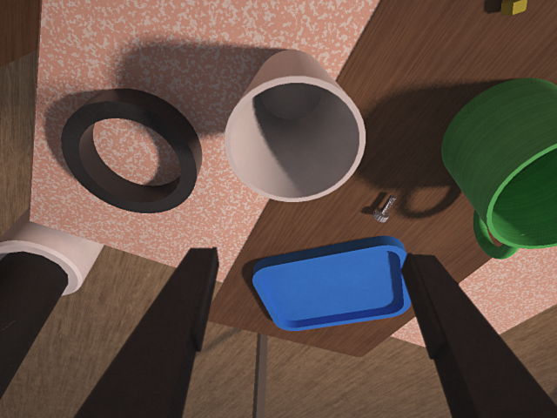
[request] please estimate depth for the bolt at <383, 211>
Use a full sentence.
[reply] The bolt at <383, 211> is at a depth of 11.9 inches.
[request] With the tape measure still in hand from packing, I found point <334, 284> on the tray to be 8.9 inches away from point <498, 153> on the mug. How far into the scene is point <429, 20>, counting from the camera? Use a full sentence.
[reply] The z-distance from the camera to point <429, 20> is 8.3 inches.
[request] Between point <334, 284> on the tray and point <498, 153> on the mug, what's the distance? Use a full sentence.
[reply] Point <334, 284> on the tray and point <498, 153> on the mug are 8.9 inches apart.
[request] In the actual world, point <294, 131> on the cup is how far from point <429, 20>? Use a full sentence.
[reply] From point <294, 131> on the cup to point <429, 20> it is 4.3 inches.
